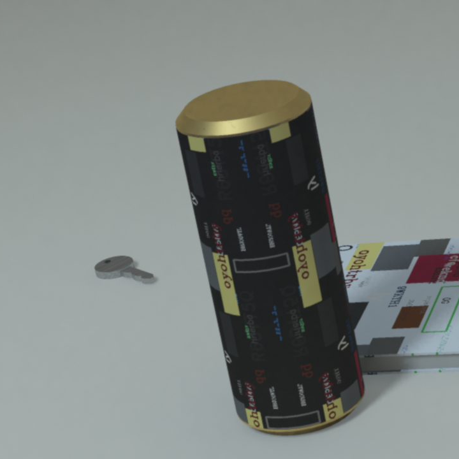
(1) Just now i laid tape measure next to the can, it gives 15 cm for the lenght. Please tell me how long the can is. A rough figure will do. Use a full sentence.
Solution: Along its longest axis, the can measures 15 cm.
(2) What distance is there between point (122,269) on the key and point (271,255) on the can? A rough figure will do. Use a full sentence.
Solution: The vector from point (122,269) on the key to point (271,255) on the can has a length of 25 cm.
